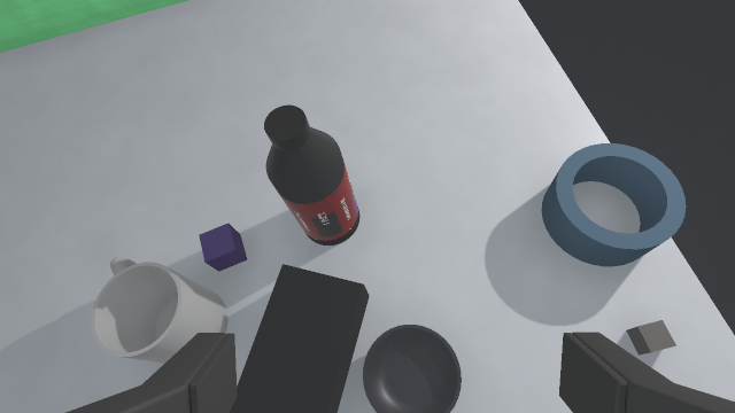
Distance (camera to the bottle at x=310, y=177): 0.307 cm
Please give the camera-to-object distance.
It looks closer to 0.307 m, so I'd double-check that 0.307 cm.

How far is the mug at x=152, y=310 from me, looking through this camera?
0.39 m.

